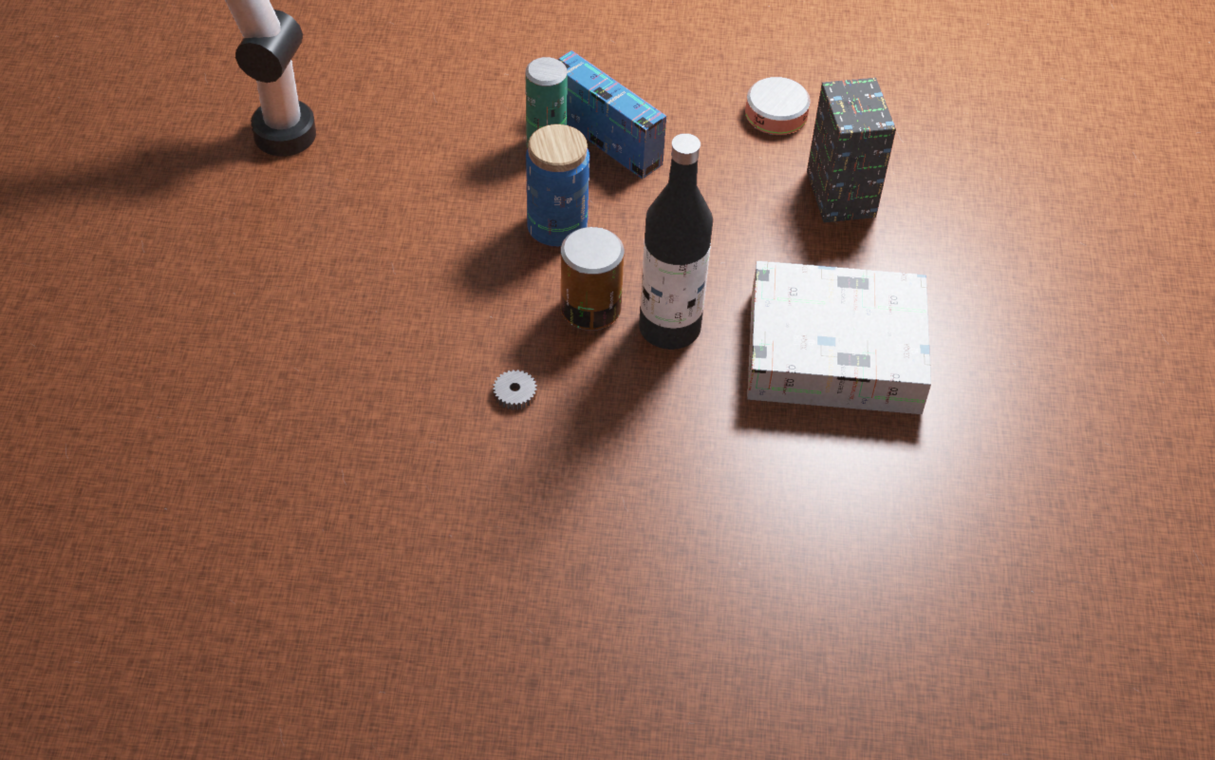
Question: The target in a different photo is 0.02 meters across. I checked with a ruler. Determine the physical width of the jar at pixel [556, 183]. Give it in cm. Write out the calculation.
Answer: Depth ≈ 195.8 cm
Opposite edges: (527, 185), (588, 185)
Span in the image = 588 - 527 = 61 px
Focal length ≈ 1610 px
Actual span = depth × span in the image / focal length = 195.8 × 61 / 1610 = 7.4 cm
